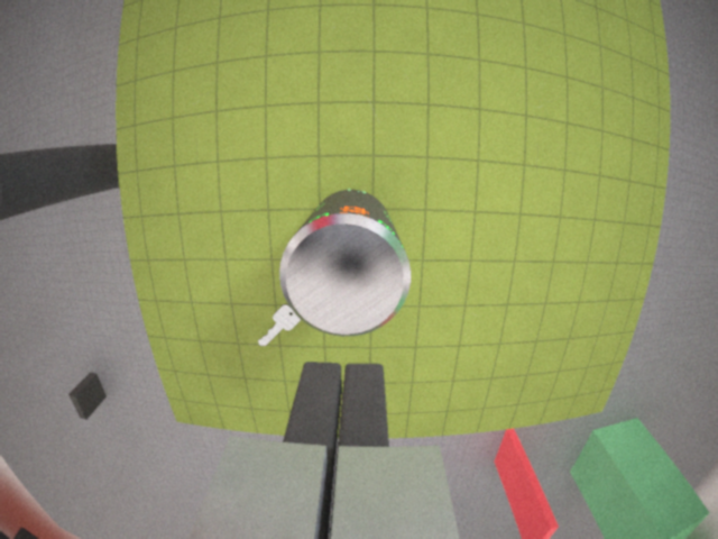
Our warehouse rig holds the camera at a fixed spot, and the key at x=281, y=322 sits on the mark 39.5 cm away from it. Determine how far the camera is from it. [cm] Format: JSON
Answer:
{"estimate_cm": 39.5}
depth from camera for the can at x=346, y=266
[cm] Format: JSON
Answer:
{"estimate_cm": 21}
